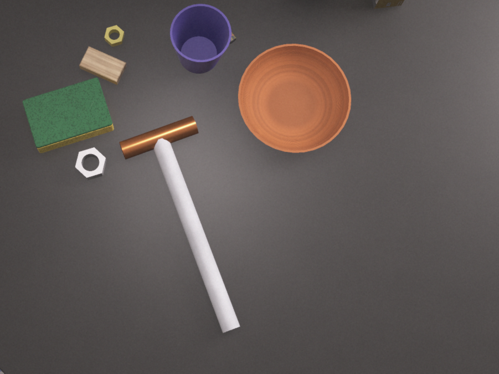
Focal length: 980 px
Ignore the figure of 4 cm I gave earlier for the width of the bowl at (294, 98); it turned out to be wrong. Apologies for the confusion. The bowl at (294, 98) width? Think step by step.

Depth ≈ 138.4 cm
Edge pixels: (255, 58), (334, 137)
Span in pixels = √((334 − 255)² + (137 − 58)²) = 112 px
Real span = depth × span in pixels ÷ focal length = 138.4 × 112 ÷ 980 = 15.8 cm
